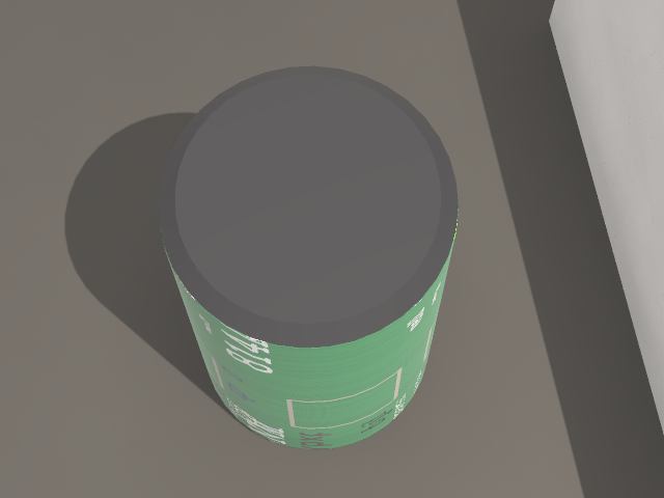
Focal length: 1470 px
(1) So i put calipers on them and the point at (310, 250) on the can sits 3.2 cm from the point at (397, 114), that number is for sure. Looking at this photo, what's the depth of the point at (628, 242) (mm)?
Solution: 366 mm from the camera.
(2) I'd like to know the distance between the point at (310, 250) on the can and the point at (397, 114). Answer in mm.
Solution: Using the given value, 32 mm.
